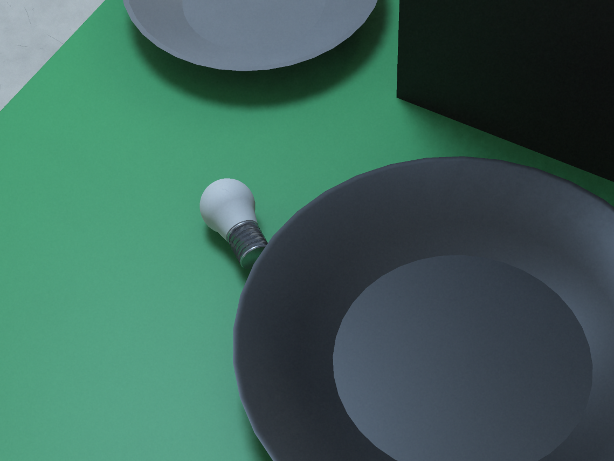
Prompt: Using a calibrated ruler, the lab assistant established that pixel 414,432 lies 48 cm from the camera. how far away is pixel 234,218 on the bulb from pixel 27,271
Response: 8.4 cm

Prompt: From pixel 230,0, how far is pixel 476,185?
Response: 15.5 cm

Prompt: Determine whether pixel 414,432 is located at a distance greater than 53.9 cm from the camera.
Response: No

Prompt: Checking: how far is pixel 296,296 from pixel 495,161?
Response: 9.6 cm

